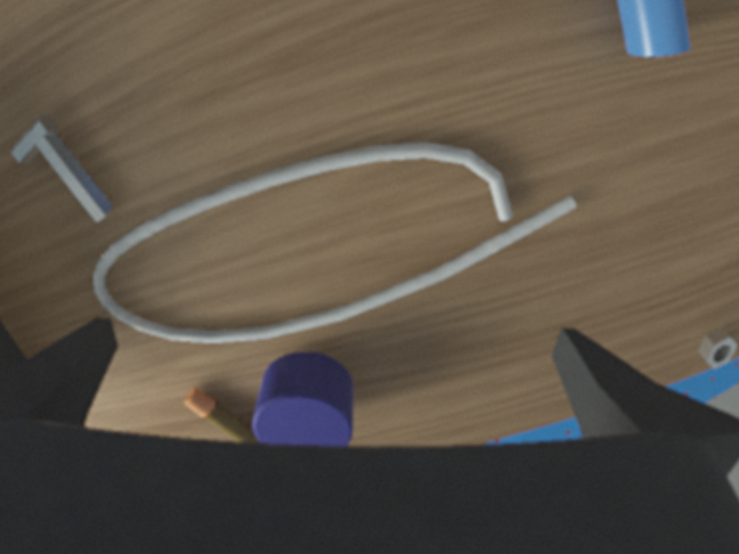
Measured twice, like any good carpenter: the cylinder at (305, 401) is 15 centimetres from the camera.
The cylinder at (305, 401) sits 15 centimetres from the camera.
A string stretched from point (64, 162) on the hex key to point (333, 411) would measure 11 centimetres.
